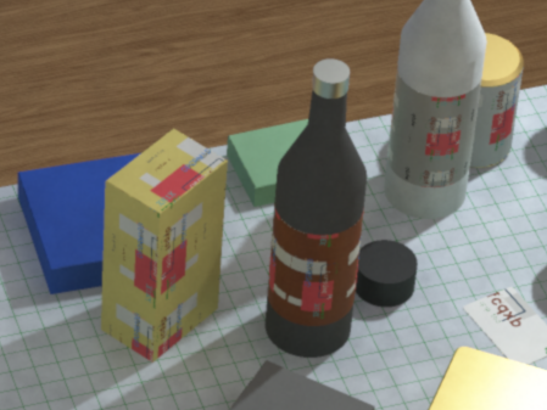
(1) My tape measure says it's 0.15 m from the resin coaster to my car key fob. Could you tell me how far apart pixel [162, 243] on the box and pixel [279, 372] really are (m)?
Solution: 0.15
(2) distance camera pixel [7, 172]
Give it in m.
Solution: 4.16
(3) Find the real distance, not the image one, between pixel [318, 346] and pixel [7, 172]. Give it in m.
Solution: 1.44
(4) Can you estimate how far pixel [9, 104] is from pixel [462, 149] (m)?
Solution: 1.48
